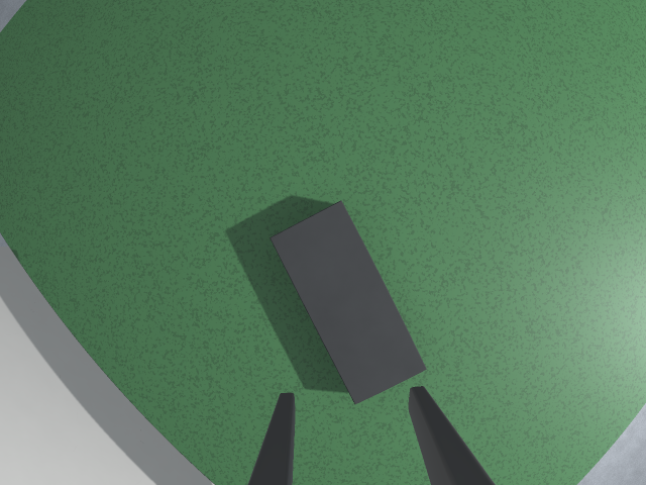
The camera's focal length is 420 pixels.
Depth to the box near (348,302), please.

36.3 cm.

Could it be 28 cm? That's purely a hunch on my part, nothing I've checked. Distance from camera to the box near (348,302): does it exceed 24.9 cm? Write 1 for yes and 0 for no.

1

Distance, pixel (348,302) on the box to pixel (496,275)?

15.2 cm.

